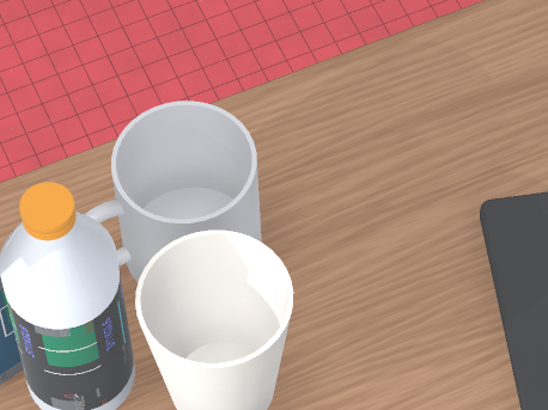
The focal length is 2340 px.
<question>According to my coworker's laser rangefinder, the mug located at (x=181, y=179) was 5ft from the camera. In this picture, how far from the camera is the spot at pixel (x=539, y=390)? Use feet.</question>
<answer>about 5ft</answer>
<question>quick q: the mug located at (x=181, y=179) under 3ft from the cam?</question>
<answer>no</answer>
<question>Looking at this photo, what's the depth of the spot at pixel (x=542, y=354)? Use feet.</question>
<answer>about 5ft</answer>
